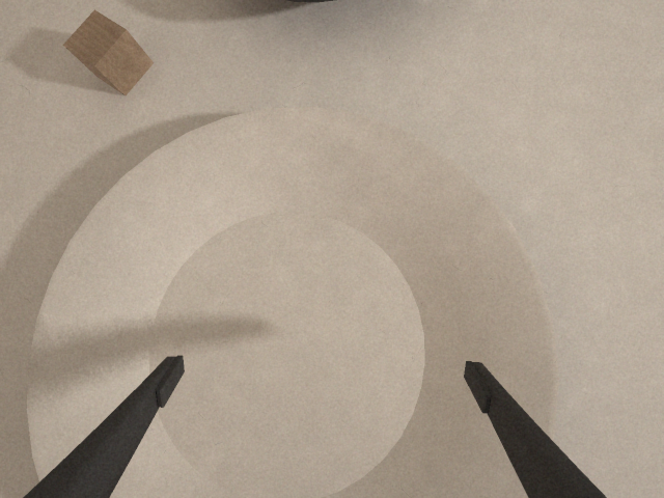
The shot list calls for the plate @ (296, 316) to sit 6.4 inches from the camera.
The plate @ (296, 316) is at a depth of 7.4 inches.
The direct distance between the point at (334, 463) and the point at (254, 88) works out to 7.6 inches.
